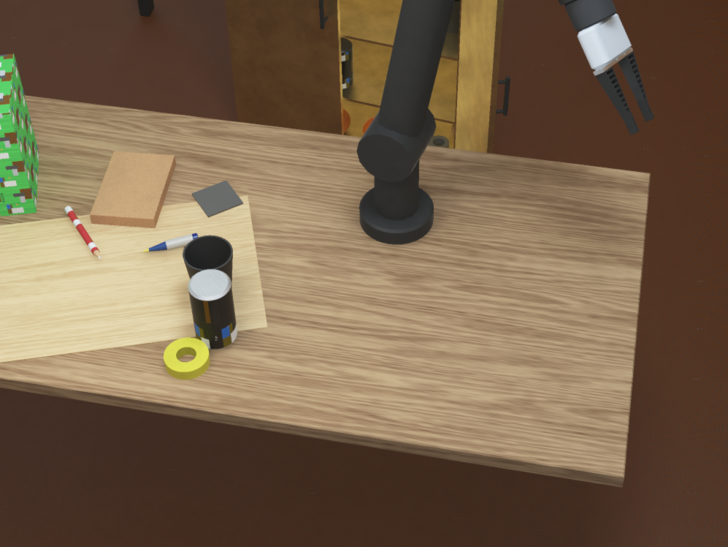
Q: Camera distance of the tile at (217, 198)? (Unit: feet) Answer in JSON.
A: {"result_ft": 7.6}
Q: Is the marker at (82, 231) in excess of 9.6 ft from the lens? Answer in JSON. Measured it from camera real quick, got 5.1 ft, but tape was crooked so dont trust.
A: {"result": false}
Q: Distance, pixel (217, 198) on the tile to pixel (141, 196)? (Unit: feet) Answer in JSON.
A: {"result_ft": 0.4}
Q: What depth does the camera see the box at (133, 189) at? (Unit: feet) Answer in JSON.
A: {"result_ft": 7.6}
